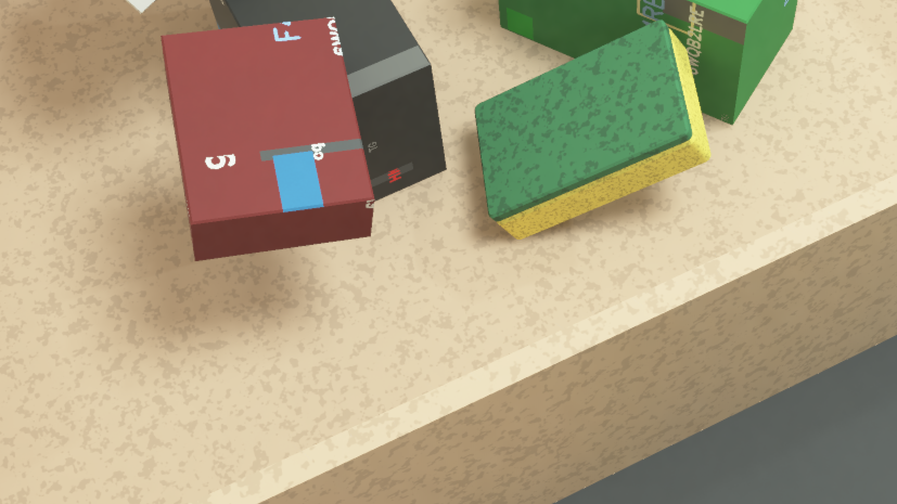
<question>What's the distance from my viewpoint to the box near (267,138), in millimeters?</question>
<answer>Approximately 555 mm.</answer>
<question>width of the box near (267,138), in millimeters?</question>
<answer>I'd estimate 68 mm.</answer>
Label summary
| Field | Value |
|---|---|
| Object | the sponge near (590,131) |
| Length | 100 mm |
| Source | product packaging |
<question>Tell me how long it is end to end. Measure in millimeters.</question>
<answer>100 mm, as you mentioned.</answer>
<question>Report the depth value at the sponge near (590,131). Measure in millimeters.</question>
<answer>The camera is 625 mm from the sponge near (590,131).</answer>
